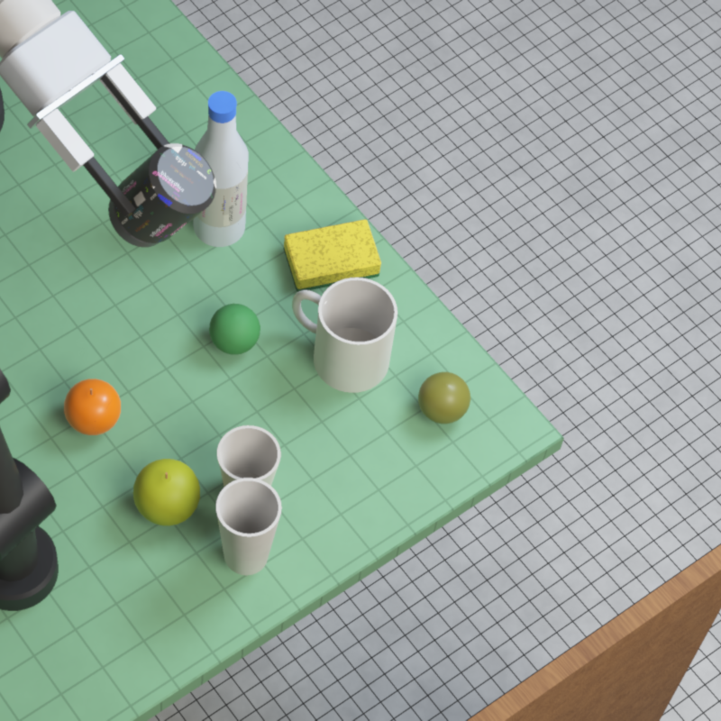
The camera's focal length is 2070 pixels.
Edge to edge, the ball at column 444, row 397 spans 5 centimeters.
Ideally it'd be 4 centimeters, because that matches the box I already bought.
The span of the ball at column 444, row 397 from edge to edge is 5 centimeters.
